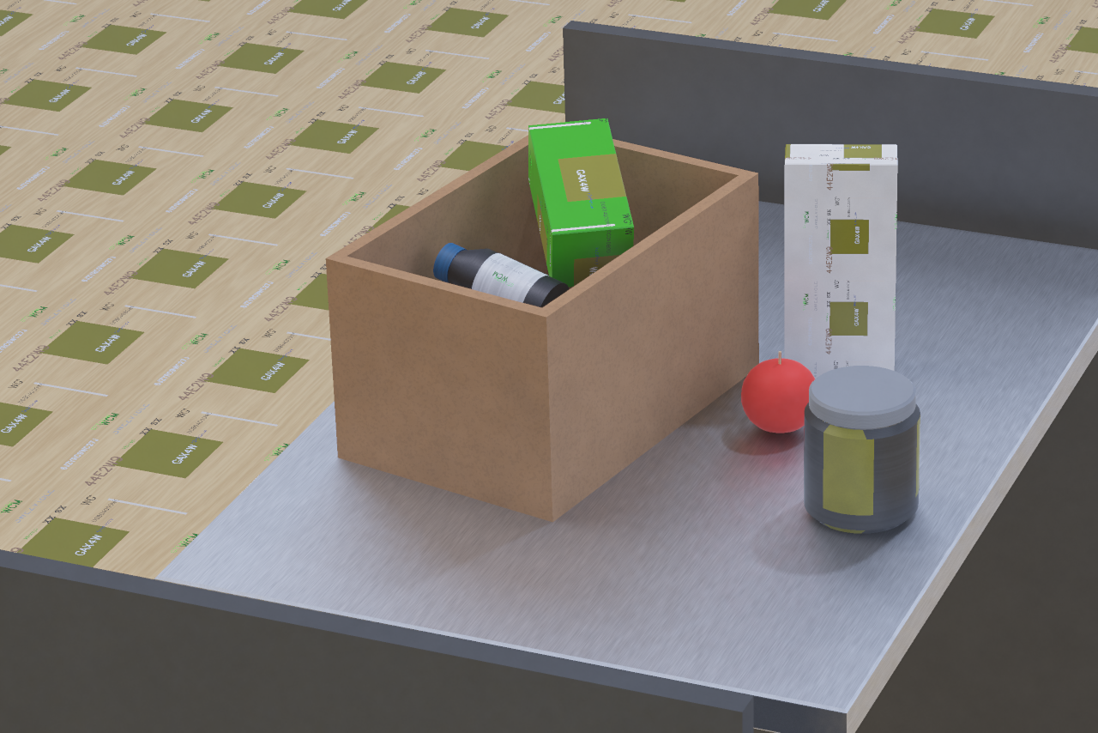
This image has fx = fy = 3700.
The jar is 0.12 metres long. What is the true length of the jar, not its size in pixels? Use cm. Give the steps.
Real span ≈ 12.0 cm (given)
So the length is 12.0 cm.
